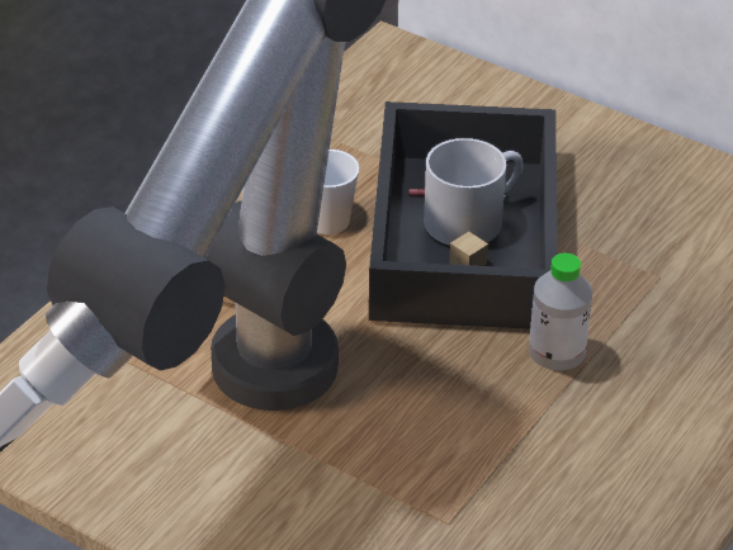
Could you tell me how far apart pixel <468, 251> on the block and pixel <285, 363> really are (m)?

0.27 meters

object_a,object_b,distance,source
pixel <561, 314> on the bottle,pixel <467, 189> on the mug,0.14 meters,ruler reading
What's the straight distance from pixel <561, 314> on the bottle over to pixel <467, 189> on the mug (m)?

0.14 meters

